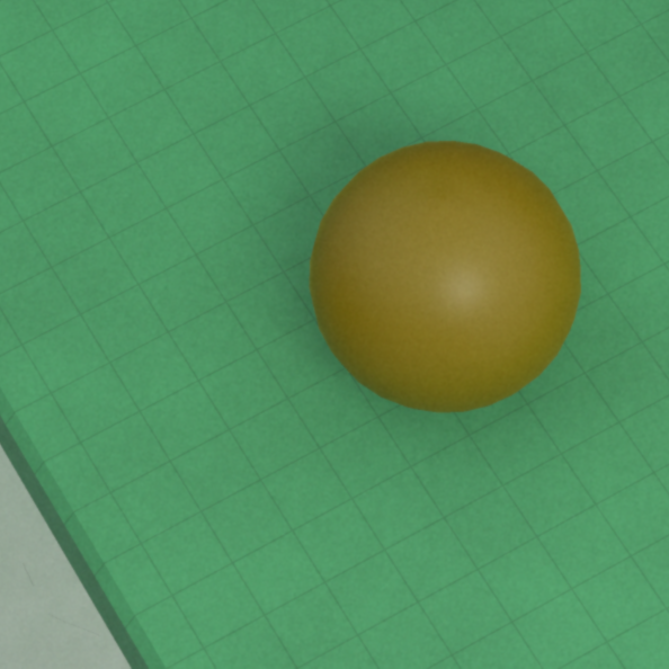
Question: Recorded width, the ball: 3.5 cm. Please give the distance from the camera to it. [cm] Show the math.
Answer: True size ≈ 3.5 cm, as given
Endpoints: (310, 277), (580, 277)
Size in pixels = 580 − 310 = 270 px
Focal length ≈ 3760 px
Depth = focal length × true size ÷ size in pixels = 3760 × 3.5 ÷ 270 = 48.7 cm
